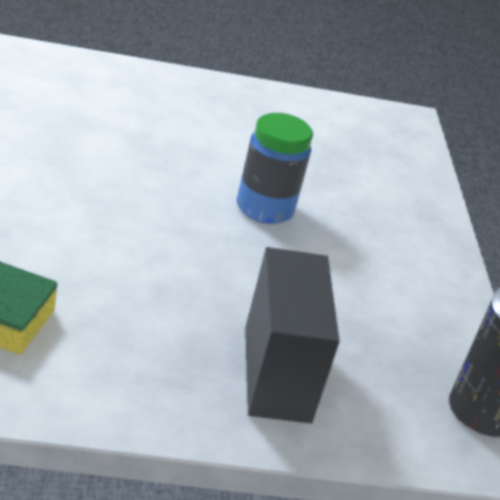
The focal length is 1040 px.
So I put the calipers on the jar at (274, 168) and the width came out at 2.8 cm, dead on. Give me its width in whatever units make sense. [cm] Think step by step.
True size ≈ 2.8 cm (given)
Answer: 2.8 cm
